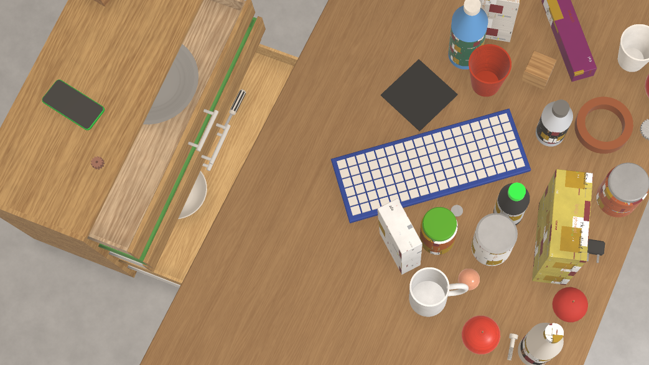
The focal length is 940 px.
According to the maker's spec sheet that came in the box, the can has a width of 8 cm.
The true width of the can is 8 cm.
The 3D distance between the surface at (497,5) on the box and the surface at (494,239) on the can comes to 49 cm.
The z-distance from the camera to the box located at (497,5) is 193 cm.
